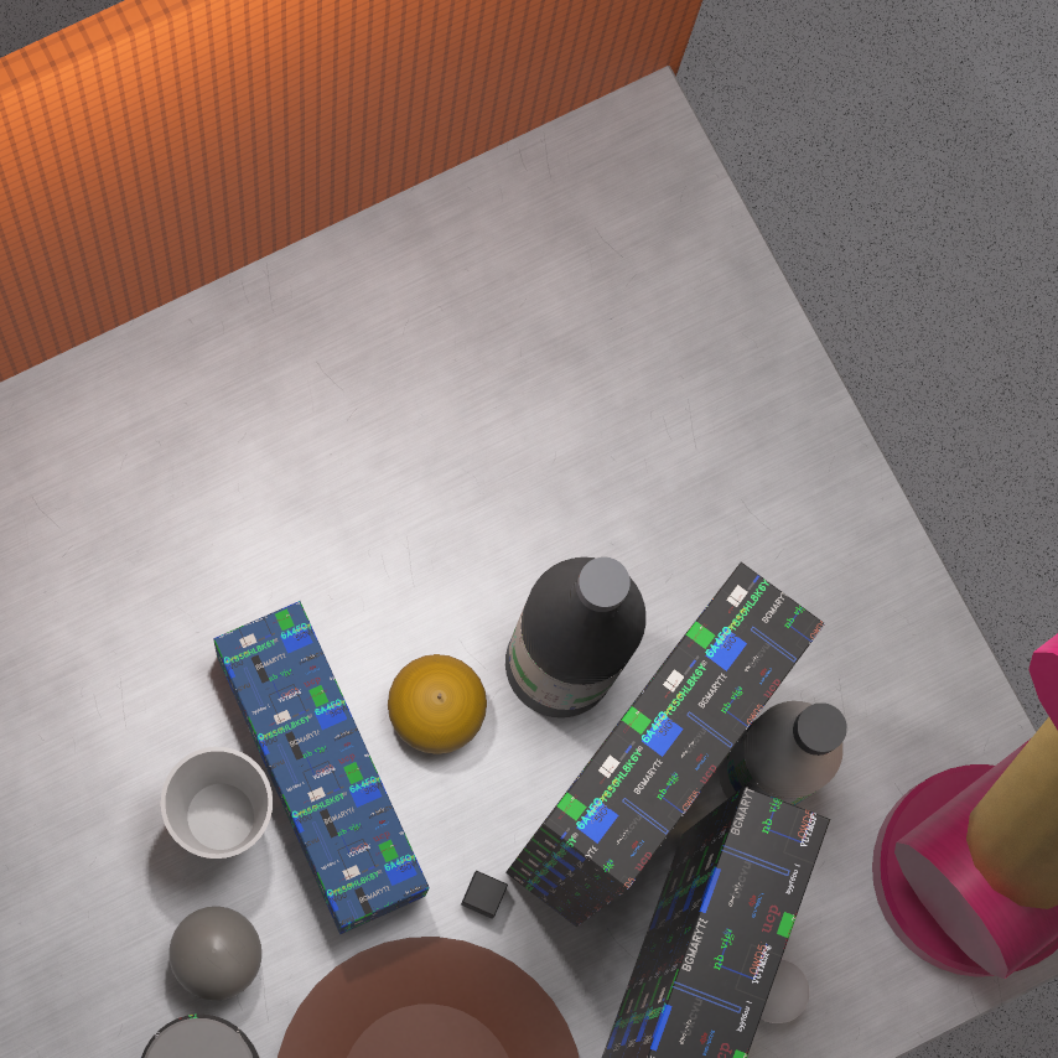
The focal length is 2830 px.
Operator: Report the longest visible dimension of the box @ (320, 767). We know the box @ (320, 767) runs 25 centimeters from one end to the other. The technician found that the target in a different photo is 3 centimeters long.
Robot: It's 25 centimeters long.
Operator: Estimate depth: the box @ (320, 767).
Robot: Depth: 219 centimeters.
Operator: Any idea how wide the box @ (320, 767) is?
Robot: 8 centimeters
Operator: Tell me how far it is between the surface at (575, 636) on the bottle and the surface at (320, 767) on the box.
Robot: 26 centimeters
